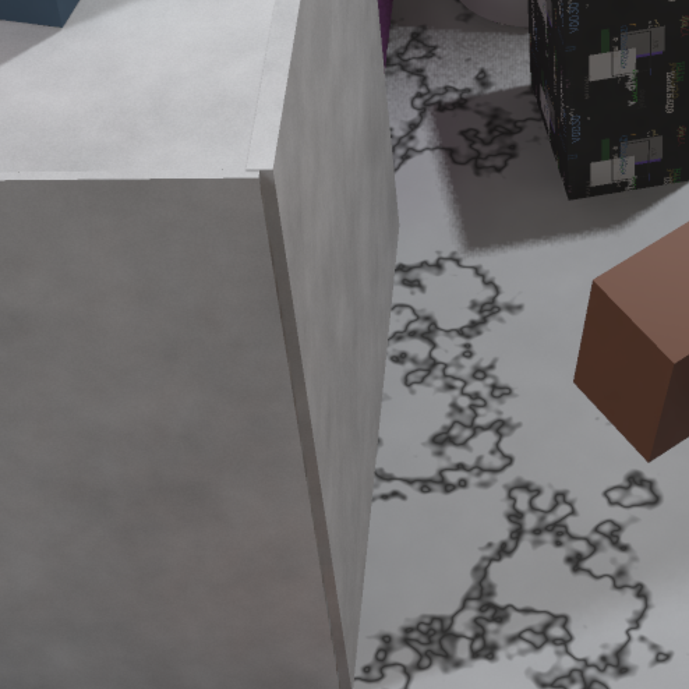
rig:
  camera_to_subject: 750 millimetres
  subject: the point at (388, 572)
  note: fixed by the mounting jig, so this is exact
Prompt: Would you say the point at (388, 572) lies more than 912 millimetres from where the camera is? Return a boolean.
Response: False

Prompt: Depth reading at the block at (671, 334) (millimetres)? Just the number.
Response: 505

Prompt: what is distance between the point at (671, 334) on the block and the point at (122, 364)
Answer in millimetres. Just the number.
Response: 169

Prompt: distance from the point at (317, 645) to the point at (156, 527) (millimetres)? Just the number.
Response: 73

